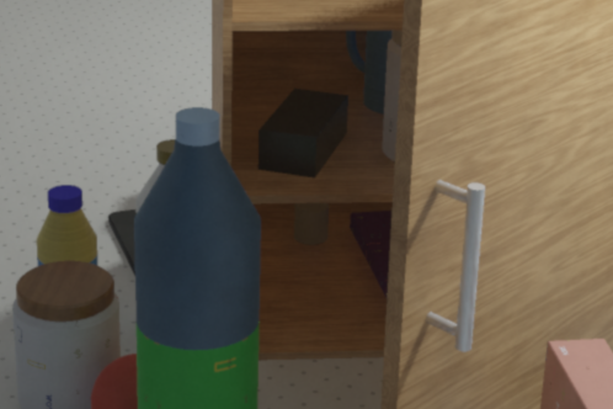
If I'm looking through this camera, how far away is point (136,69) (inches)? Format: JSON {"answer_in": 75.9}
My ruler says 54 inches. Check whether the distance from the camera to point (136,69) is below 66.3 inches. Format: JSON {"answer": true}
